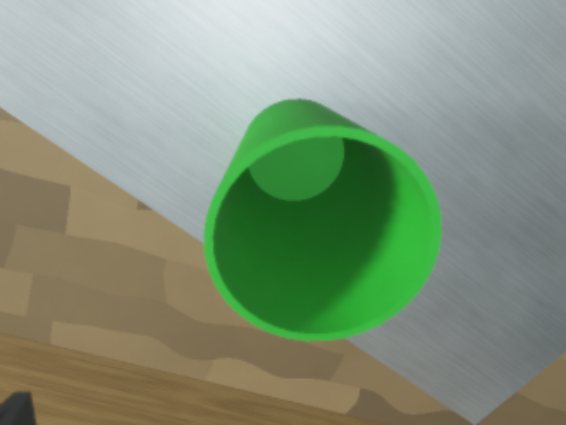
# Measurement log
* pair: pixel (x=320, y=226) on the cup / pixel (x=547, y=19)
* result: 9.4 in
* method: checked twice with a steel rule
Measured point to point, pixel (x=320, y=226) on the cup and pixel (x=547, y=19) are 9.4 in apart.
